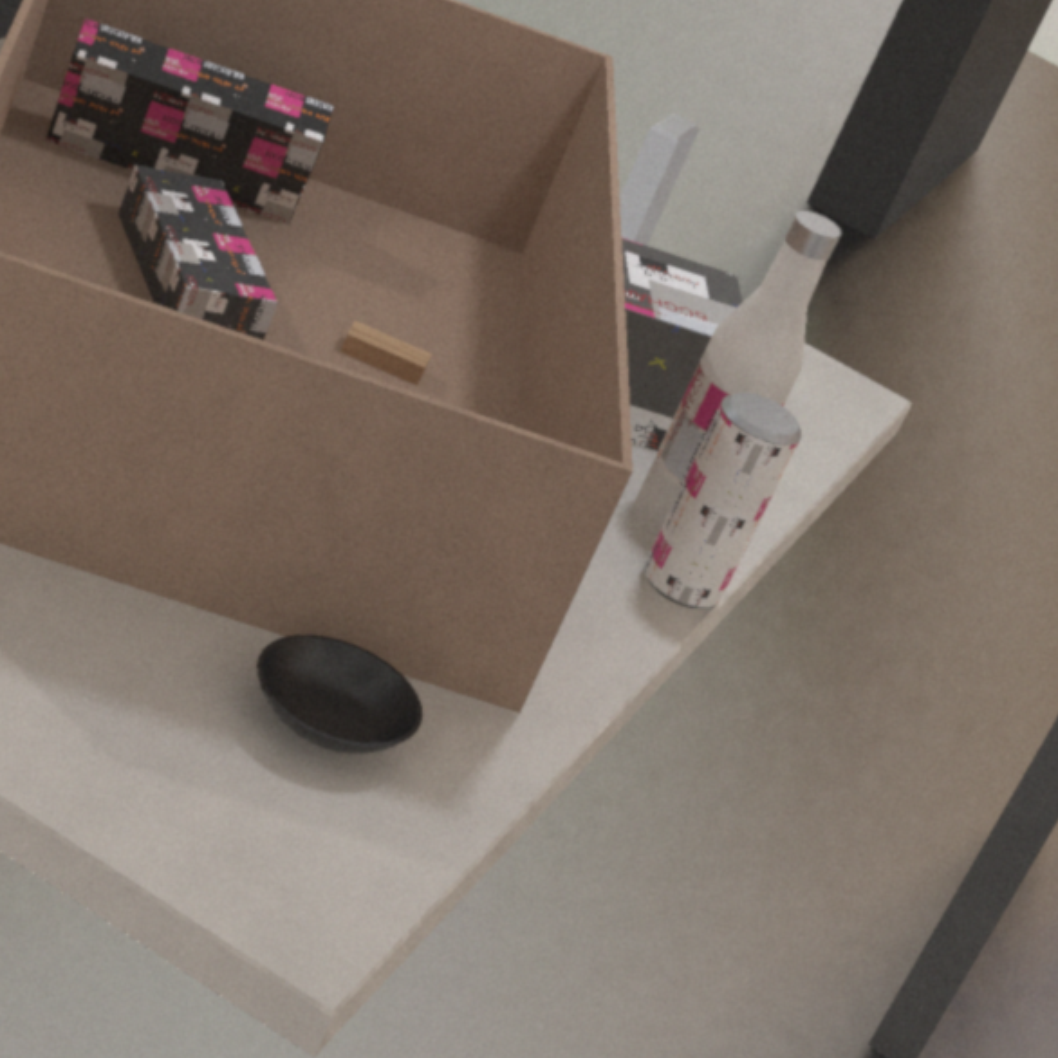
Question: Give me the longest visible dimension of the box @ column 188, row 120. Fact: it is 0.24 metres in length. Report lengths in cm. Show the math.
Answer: True span = 24.0 cm (from the question)
There's nothing to calculate: the length is 24.0 cm.
